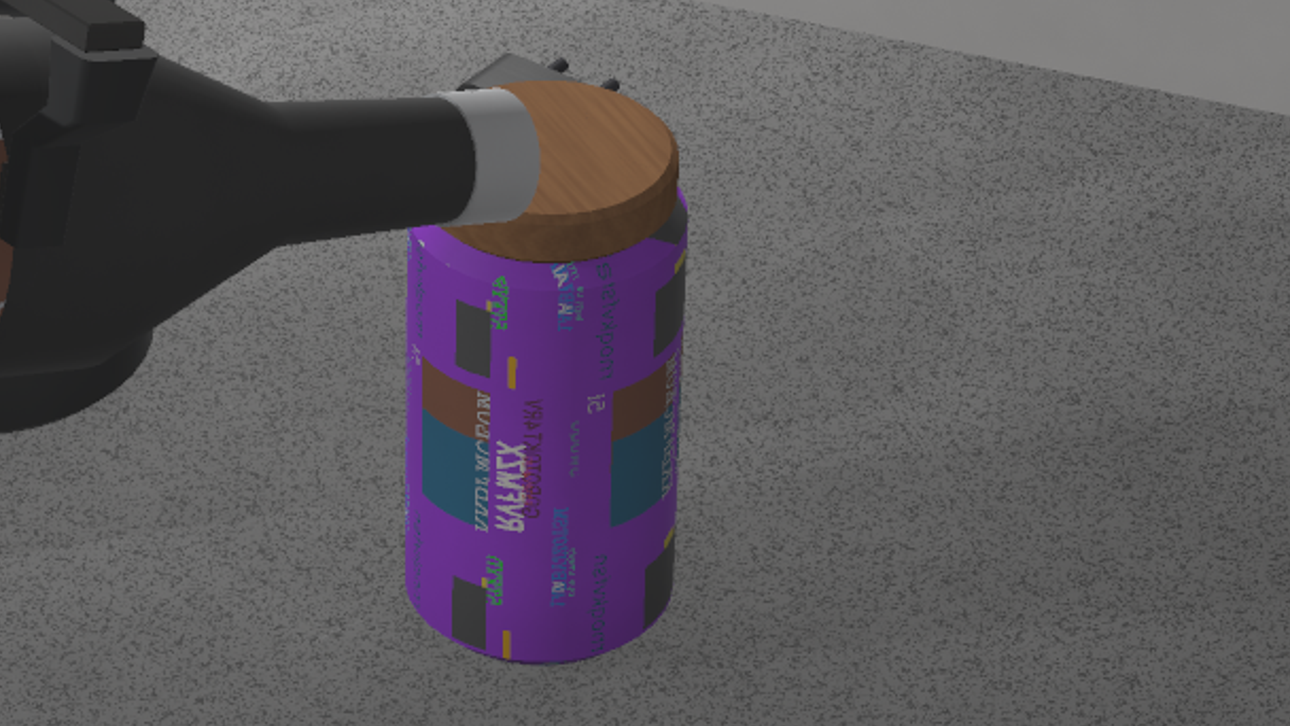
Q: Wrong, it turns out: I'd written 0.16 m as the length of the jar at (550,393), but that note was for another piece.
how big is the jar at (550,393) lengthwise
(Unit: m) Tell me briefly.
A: It measures roughly 0.15 m.
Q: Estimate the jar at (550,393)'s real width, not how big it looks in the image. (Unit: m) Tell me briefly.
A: About 0.07 m across.
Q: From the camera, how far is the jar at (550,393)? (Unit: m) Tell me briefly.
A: Estimated at 1.44 m.
